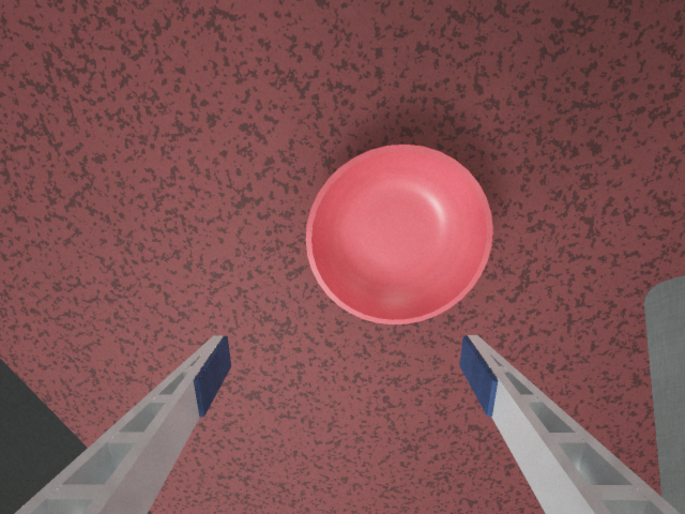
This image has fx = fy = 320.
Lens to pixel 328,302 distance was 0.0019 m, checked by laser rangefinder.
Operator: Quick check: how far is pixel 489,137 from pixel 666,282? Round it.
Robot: 0.14 m
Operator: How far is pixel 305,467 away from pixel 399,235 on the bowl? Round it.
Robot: 0.2 m
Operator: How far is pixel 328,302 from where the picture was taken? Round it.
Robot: 0.0019 m can't be right. It looks like about 0.21 m.
